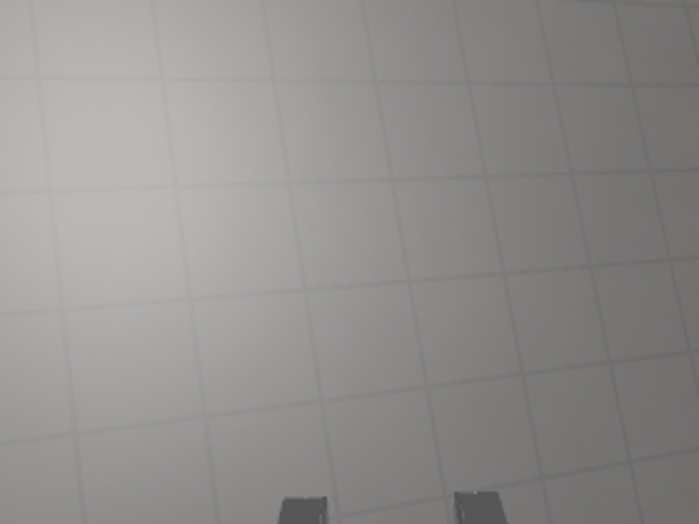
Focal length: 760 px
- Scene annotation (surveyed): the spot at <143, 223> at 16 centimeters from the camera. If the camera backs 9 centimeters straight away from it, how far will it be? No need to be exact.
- 25 centimeters
